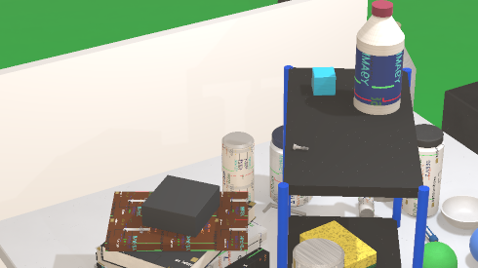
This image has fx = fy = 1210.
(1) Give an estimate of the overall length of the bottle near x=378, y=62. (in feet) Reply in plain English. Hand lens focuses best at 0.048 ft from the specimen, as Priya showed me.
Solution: Looks like 0.5 ft.
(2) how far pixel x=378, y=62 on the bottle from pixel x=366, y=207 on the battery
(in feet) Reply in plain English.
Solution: My estimate is 1.3 ft.
